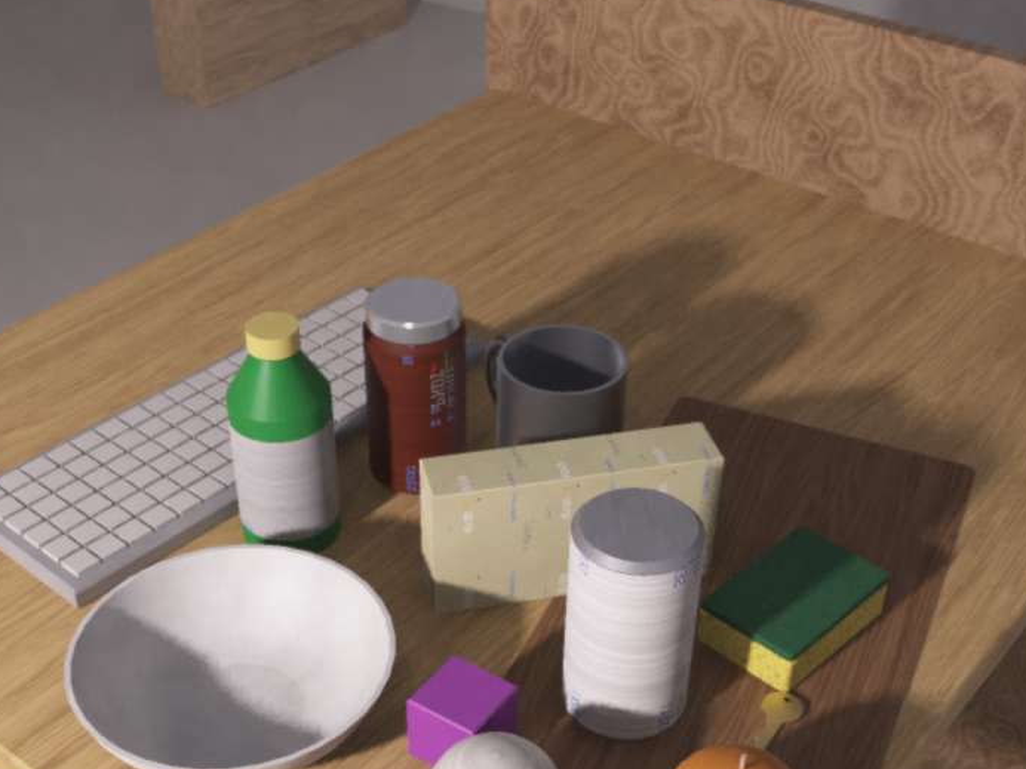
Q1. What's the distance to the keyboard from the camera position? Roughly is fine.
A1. Approximately 0.94 m

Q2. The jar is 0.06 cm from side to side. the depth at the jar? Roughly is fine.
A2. Approximately 0.88 m

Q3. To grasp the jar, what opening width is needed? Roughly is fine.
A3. 0.06 cm can't be right. It looks like about 0.06 m.

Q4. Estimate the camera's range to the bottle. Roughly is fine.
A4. Approximately 0.83 m

